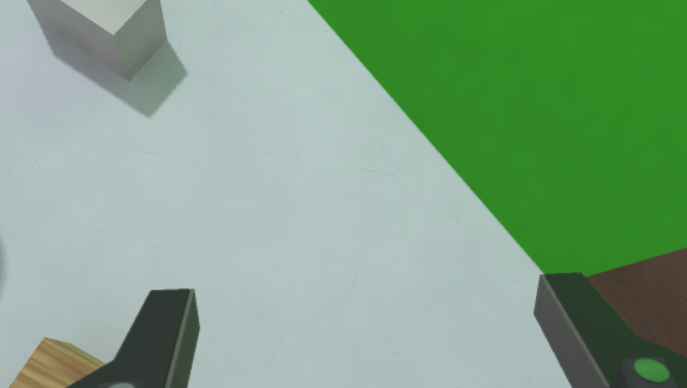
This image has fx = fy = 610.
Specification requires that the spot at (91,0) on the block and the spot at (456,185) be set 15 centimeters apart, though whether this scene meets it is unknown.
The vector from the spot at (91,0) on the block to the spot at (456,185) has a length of 20.7 centimeters.
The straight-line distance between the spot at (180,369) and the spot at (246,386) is 20.2 centimeters.
